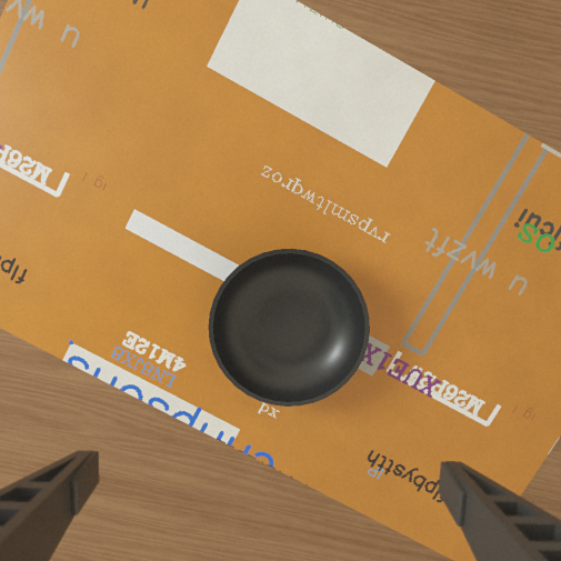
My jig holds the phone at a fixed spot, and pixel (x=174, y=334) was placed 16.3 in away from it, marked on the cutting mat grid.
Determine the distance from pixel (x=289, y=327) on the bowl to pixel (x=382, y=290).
~3.2 in
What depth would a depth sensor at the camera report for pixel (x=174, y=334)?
16.3 in
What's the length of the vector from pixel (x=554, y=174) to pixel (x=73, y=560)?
~20.3 in
